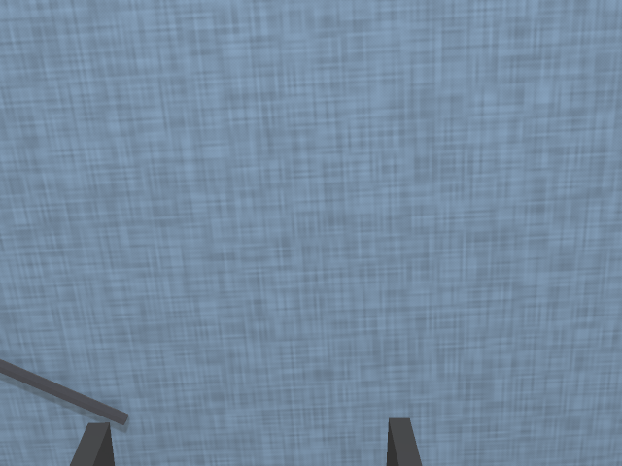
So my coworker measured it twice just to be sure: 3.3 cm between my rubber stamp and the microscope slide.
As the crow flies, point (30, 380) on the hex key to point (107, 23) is 13 cm.
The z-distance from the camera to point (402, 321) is 24.9 cm.
